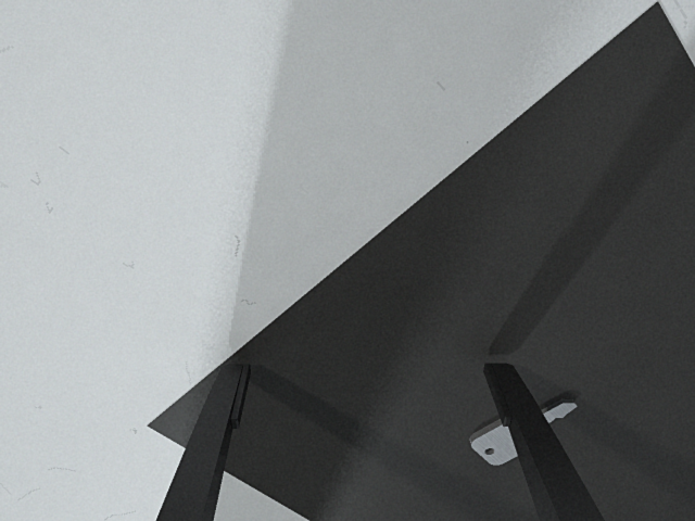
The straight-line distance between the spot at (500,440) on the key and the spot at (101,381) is 15.2 cm.
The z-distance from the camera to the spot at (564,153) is 14.1 cm.
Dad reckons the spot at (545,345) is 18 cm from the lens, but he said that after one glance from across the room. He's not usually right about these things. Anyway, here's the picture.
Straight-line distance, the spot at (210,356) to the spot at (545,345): 11.8 cm.
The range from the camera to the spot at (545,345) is 17.7 cm.
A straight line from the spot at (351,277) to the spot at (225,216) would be 4.3 cm long.
